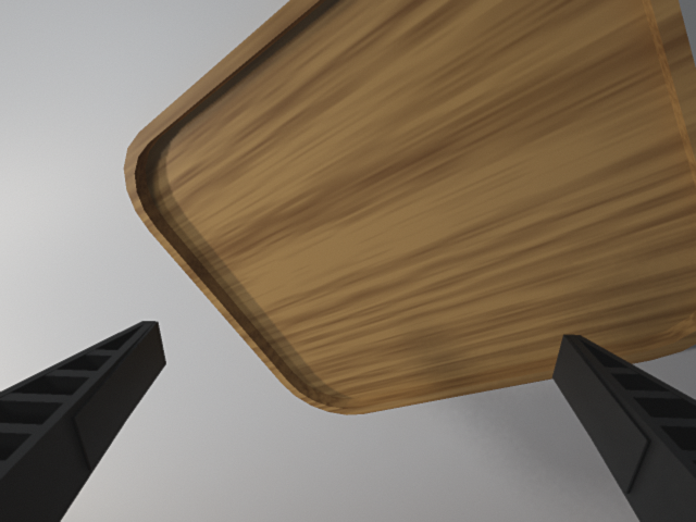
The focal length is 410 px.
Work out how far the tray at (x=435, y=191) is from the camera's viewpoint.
~170 millimetres.
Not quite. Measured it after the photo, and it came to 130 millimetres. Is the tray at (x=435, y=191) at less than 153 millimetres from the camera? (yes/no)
Yes.
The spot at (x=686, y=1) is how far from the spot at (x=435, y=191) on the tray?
~71 millimetres.
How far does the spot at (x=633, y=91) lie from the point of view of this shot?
~102 millimetres.
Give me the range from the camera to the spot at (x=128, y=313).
~211 millimetres.
